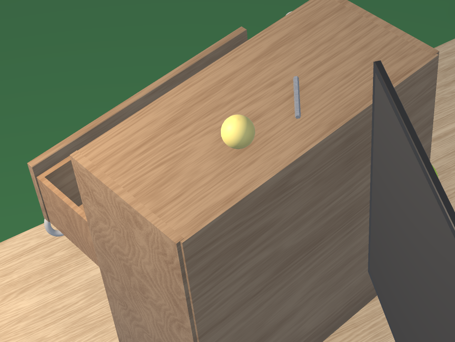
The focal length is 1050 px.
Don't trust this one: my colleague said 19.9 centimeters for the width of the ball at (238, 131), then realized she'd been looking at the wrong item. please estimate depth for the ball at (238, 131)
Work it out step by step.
Actual size ≈ 3.9 cm
Edges: (221, 131), (254, 131)
Apparent size = 254 - 221 = 33 px
Distance = focal length × actual size / apparent size = 1050 × 3.9 / 33 = 124.1 cm
